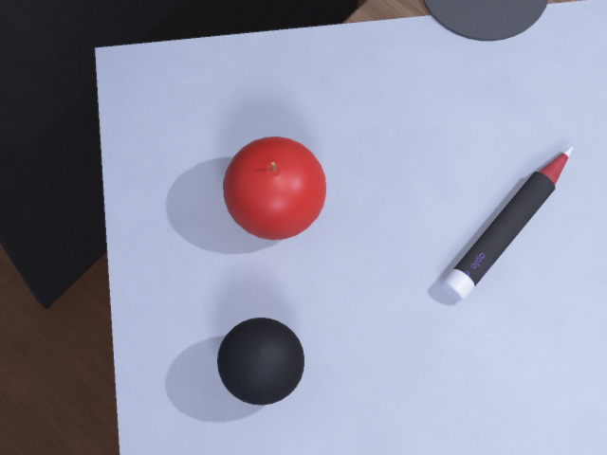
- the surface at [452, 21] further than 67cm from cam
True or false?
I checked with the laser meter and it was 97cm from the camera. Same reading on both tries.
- True.
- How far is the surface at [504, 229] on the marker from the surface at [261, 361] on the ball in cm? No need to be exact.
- Approx. 19cm.
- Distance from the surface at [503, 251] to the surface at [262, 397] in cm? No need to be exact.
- Approx. 20cm.
